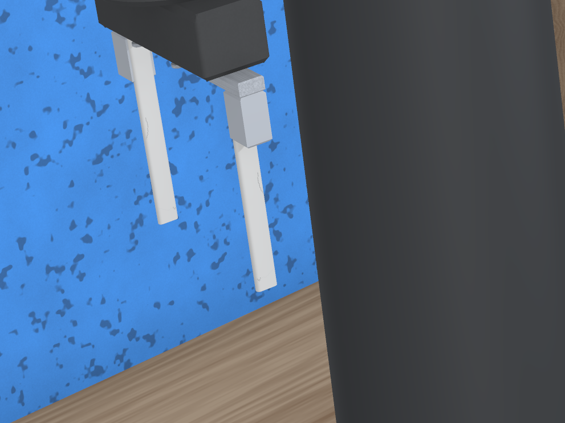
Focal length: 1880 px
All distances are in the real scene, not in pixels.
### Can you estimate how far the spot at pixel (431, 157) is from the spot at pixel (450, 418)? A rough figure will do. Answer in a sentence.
It's about 2 inches.

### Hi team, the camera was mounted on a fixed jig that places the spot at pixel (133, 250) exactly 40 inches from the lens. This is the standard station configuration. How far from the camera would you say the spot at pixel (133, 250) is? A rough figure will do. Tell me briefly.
According to the information above, 40 inches.

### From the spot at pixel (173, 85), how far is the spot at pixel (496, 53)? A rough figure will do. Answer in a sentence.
It comes to 27 inches.

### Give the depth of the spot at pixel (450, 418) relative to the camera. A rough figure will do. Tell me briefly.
Depth: 13 inches.

